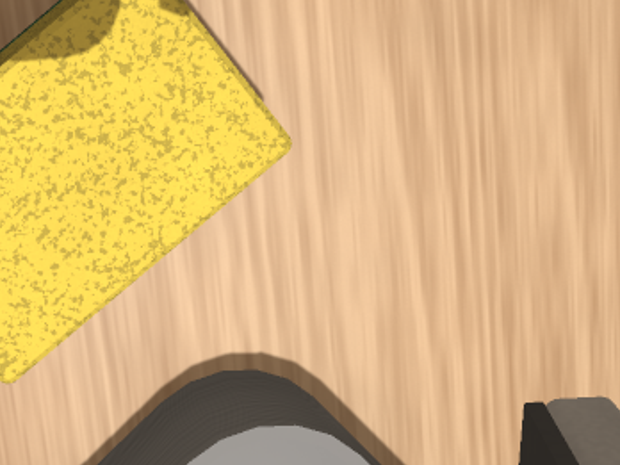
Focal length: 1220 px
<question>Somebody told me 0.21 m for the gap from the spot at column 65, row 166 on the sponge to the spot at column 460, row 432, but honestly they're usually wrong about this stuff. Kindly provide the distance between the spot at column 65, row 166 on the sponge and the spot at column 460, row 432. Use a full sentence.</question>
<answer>From the spot at column 65, row 166 on the sponge to the spot at column 460, row 432 it is 0.172 m.</answer>
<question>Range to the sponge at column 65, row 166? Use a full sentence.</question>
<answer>The distance between the lens and the sponge at column 65, row 166 is 0.318 m.</answer>
